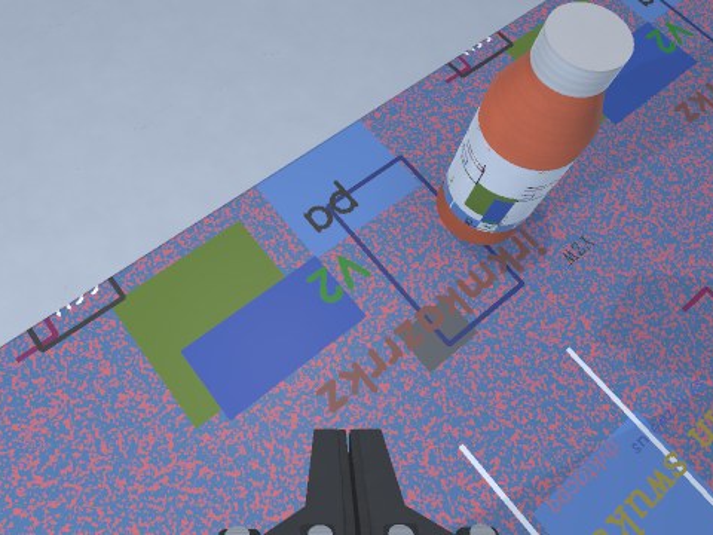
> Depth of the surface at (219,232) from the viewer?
0.282 m
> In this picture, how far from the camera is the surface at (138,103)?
1.128 m
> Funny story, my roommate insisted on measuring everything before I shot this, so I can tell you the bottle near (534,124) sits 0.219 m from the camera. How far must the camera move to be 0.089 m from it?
0.13 m
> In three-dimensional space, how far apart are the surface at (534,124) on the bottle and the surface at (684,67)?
0.212 m
